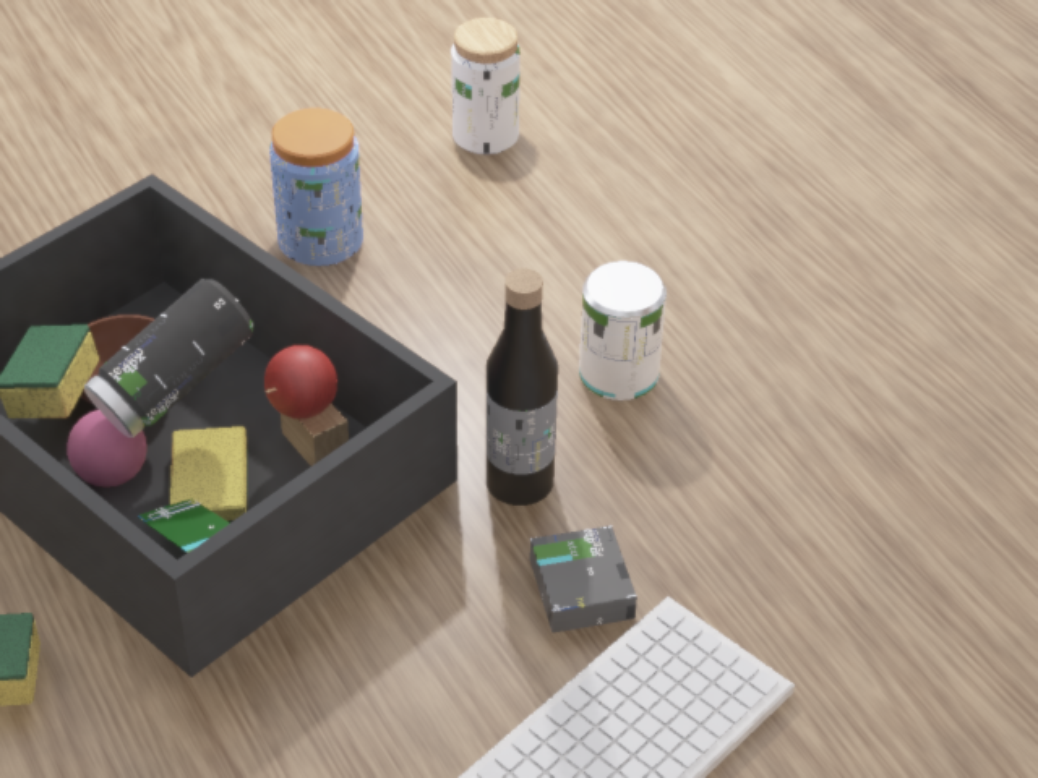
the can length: 0.12 m
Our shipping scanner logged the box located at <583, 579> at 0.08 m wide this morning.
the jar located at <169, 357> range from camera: 1.74 m
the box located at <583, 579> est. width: 0.08 m
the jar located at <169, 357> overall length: 0.16 m
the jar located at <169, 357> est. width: 0.07 m
